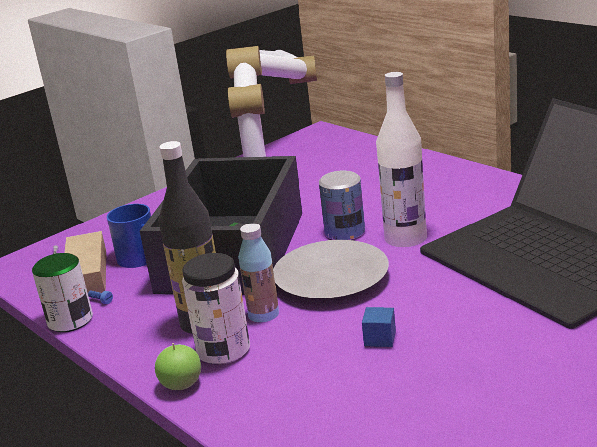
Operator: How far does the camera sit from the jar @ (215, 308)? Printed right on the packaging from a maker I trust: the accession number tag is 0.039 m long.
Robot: 1.29 m
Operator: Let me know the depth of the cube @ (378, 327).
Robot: 1.32 m
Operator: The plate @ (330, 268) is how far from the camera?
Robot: 1.55 m
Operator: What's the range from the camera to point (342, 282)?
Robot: 1.51 m
